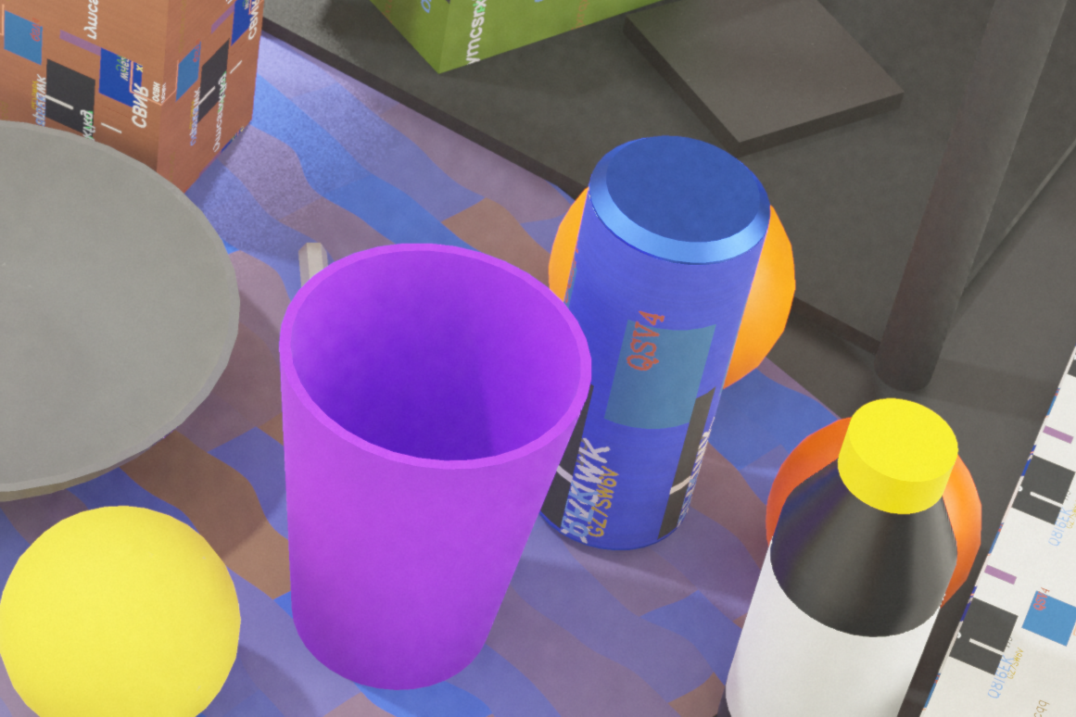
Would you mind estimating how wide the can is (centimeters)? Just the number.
4.6
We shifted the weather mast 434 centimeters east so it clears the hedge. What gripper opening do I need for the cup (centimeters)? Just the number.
7.7
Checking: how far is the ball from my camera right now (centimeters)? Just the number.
74.6
